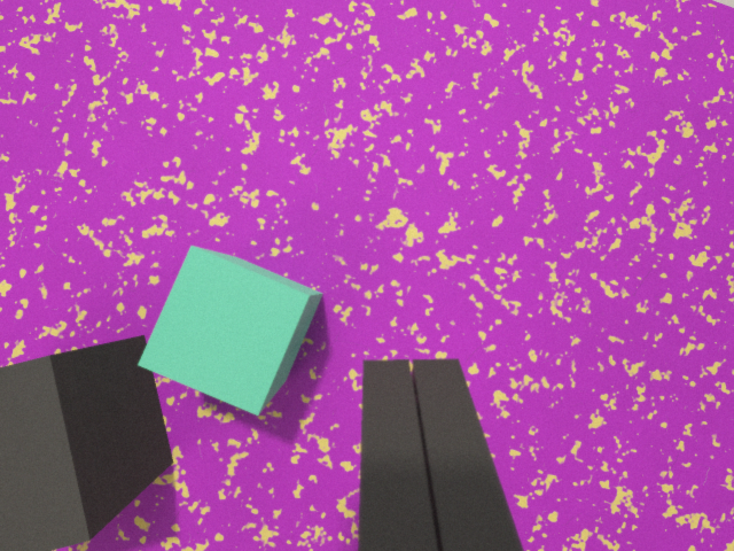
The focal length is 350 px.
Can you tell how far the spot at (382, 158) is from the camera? About 161 millimeters.
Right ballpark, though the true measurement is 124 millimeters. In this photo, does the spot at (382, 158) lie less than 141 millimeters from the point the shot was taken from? Yes.
